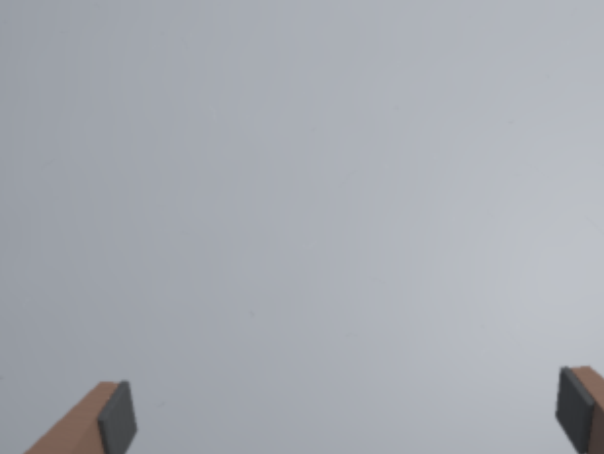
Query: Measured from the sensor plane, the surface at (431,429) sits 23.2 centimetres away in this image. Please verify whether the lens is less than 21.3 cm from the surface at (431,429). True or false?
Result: False.
